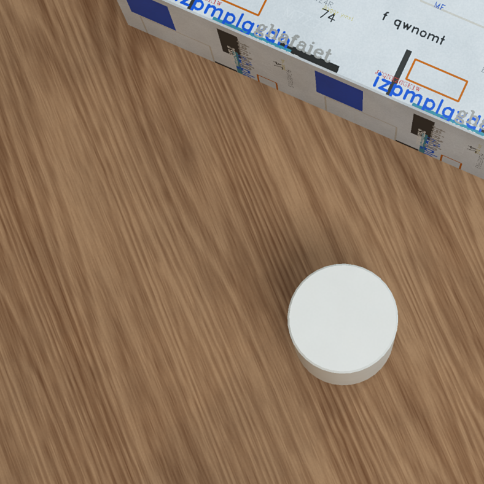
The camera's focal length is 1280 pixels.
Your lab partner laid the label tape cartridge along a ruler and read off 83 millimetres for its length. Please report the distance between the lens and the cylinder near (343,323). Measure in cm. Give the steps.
Real size ≈ 4.4 cm
Edge pixels: (288, 324), (397, 324)
Size in the image = 397 - 288 = 109 px
Depth = focal length · real size / size in the image = 1280 · 4.4 / 109 = 51.7 cm
